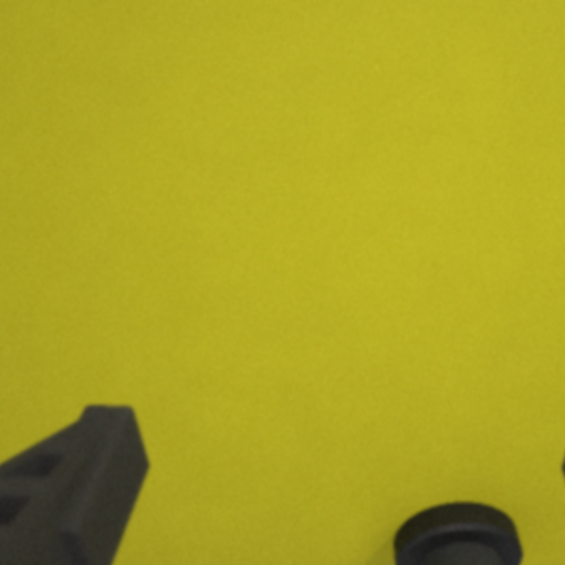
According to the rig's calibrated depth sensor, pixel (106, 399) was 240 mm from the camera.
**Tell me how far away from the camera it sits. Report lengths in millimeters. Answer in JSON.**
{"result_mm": 240}

